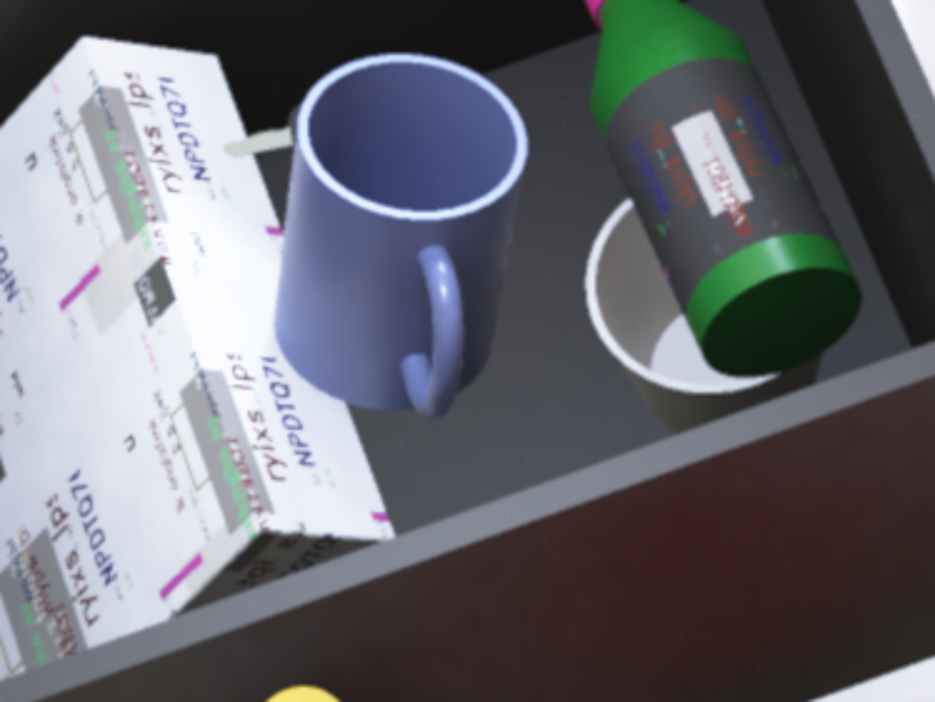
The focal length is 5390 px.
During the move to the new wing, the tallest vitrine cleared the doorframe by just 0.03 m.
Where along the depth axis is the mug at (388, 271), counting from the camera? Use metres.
1.8
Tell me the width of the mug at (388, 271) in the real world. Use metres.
0.08
